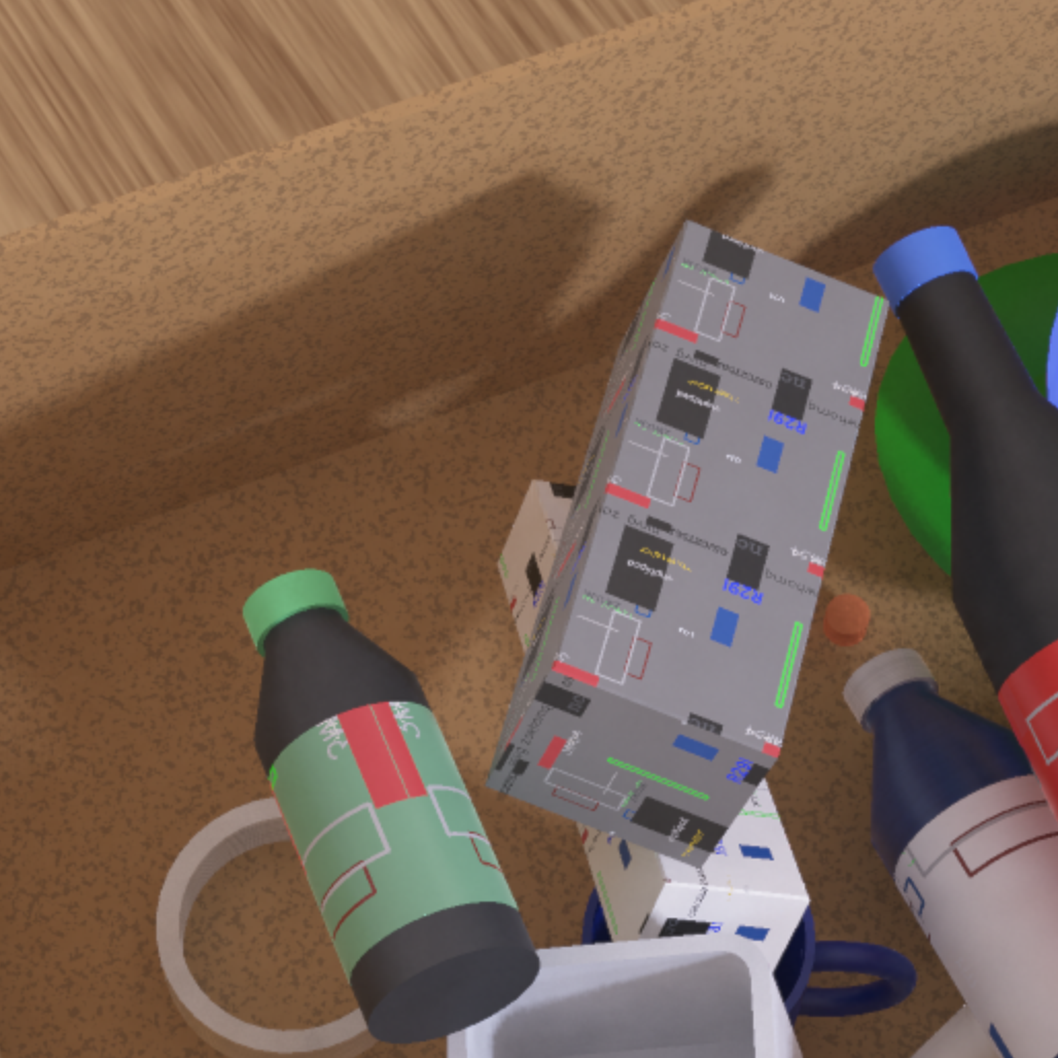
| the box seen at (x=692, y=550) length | 19 cm |
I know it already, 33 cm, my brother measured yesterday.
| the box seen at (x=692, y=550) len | 33 cm |
